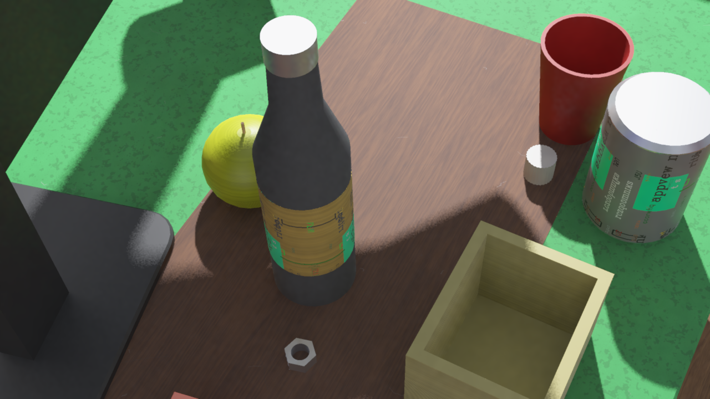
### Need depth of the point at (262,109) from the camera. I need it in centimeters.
Roughly 76.7 cm

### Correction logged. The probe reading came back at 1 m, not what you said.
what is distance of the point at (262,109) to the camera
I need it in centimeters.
100 cm

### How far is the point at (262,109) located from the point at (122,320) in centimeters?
Roughly 28.9 cm

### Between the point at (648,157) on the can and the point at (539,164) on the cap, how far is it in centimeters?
Roughly 14.4 cm

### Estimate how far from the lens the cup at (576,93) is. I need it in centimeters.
Roughly 88.3 cm

